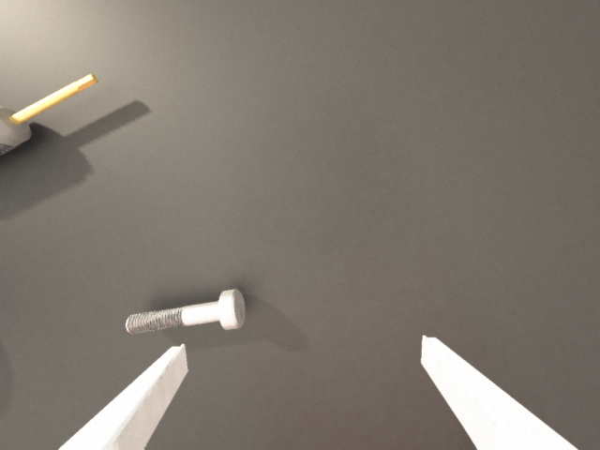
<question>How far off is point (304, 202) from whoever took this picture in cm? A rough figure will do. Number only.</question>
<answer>16</answer>
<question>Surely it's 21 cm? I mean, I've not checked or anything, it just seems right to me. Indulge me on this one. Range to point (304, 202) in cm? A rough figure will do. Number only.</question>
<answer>16</answer>
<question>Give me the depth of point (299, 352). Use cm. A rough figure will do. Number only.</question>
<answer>18</answer>
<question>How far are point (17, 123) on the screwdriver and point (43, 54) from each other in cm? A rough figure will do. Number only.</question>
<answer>4</answer>
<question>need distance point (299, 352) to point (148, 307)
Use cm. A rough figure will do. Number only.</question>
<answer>10</answer>
